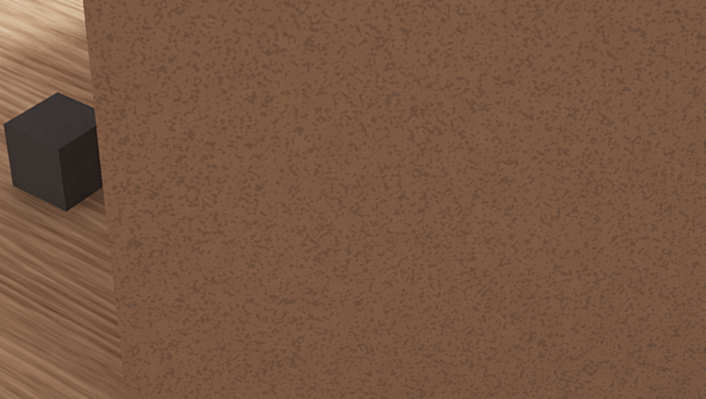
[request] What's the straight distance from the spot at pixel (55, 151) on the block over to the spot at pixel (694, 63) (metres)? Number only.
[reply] 0.329
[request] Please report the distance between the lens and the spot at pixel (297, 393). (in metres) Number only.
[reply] 0.38
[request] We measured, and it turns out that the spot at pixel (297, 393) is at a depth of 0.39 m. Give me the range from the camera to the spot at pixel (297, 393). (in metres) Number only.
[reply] 0.39
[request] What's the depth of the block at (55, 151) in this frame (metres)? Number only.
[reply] 0.597
